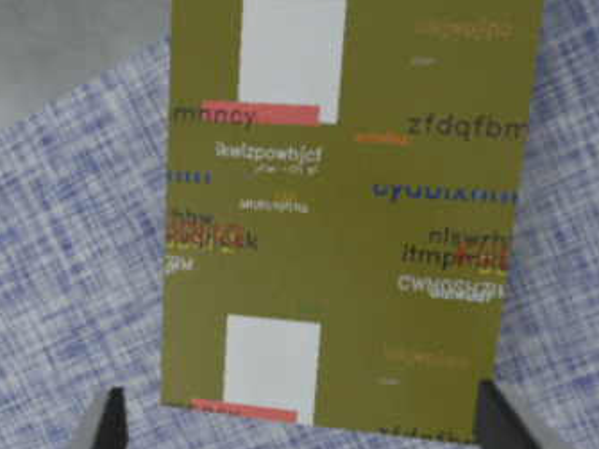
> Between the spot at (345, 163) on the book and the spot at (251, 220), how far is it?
Roughly 51 mm.
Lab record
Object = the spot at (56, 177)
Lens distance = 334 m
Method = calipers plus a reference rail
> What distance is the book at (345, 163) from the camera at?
Roughly 303 mm.
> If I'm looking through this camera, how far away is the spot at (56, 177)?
About 334 mm, going by the photo. Is 334 m a typo?
